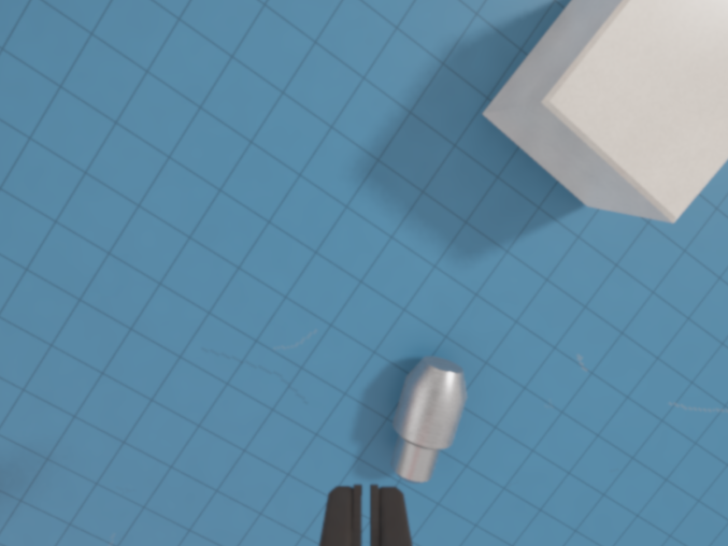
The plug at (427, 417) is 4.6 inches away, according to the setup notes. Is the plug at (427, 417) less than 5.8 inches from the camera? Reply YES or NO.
YES
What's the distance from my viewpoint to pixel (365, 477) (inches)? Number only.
5.2
